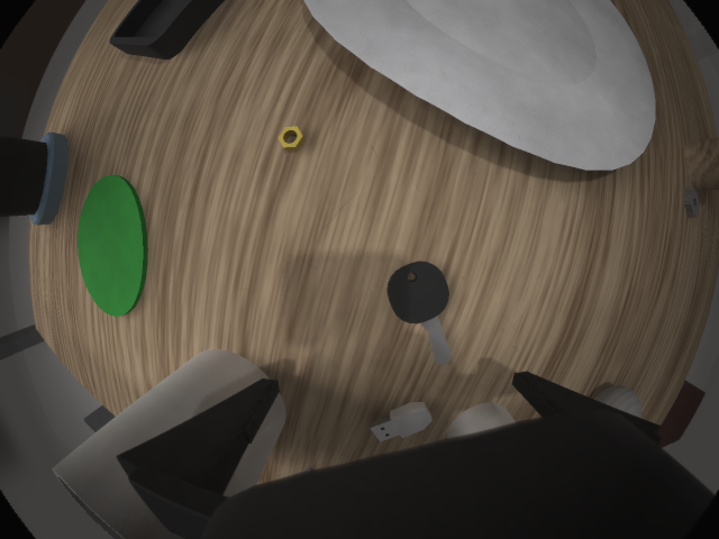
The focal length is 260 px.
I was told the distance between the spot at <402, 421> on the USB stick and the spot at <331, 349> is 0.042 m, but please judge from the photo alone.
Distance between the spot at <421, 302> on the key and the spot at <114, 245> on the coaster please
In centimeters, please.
Around 18.2 centimeters

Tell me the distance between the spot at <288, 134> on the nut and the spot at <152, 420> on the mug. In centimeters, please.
Around 12.4 centimeters

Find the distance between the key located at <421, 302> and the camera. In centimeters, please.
Around 10.7 centimeters

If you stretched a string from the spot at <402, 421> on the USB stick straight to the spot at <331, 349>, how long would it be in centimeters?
Around 4.9 centimeters

